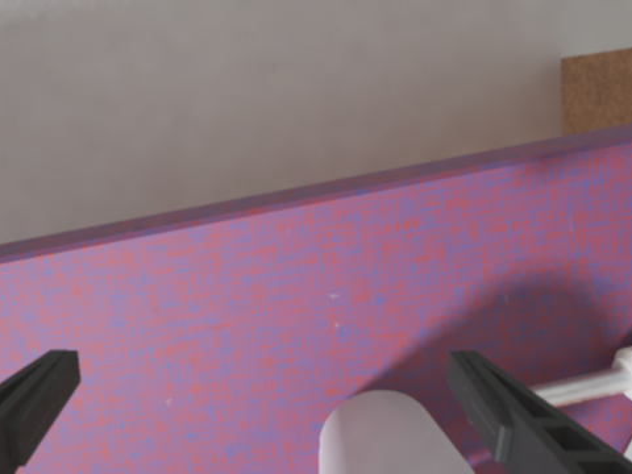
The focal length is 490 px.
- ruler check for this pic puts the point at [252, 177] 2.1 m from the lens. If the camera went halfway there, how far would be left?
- It works out to 1.05 m.
